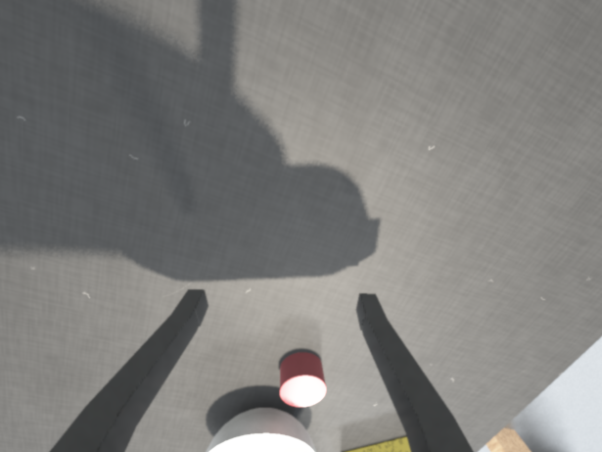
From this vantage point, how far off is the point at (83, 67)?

12.4 cm

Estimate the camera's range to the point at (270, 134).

14.3 cm

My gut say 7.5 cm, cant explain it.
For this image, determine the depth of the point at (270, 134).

14.3 cm

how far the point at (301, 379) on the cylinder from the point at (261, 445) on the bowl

12.5 cm

